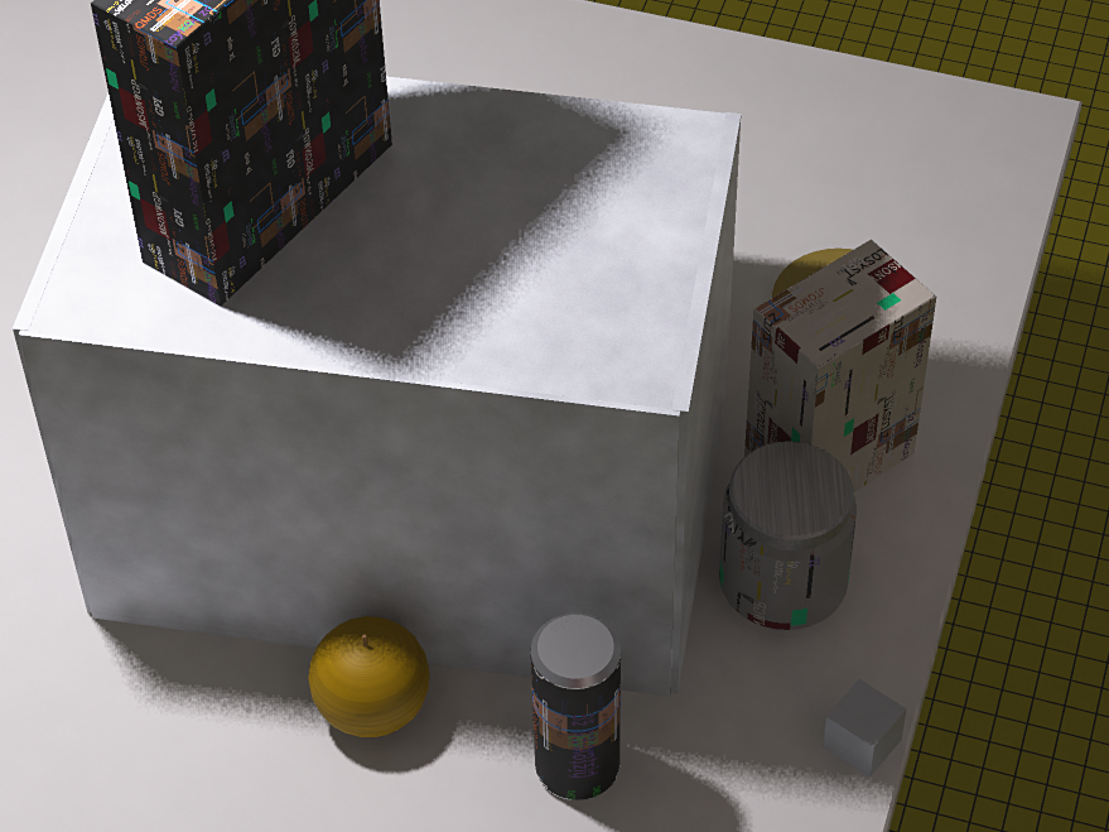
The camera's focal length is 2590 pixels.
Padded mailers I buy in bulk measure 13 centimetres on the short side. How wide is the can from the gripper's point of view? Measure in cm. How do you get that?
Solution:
Distance from the camera ≈ 153.9 cm
Endpoints: (533, 707), (620, 707)
Size in pixels = 620 - 533 = 87 px
Actual size = distance from the camera × size in pixels / focal length = 153.9 × 87 / 2590 = 5.2 cm
